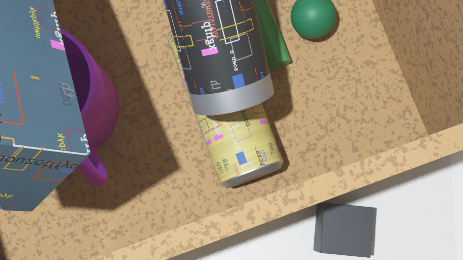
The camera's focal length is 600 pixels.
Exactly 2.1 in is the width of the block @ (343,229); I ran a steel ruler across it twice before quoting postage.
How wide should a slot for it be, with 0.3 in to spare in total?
2.4 in
